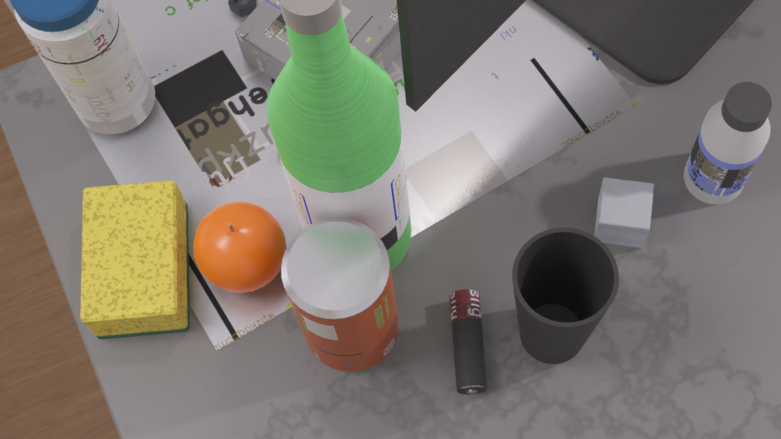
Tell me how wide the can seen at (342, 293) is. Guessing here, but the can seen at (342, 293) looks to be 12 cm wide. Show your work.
Depth ≈ 70.6 cm
Endpoints: (292, 307), (391, 282)
Span in the image = √((391 - 292)² + (307 - 282)²) = 102 px
Focal length ≈ 1170 px
Actual span = depth × span in the image / focal length = 70.6 × 102 / 1170 = 6.2 cm
